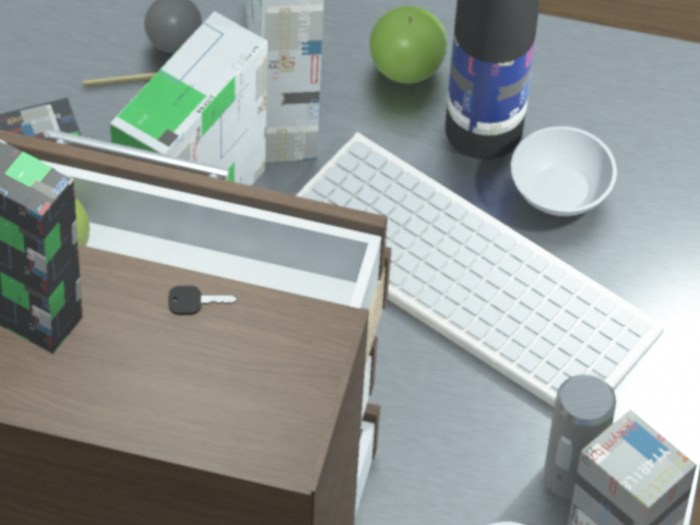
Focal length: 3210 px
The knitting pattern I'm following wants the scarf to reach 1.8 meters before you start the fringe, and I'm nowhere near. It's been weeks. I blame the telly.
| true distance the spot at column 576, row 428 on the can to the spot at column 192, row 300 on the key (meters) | 0.45 |
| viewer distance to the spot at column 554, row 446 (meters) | 2.82 |
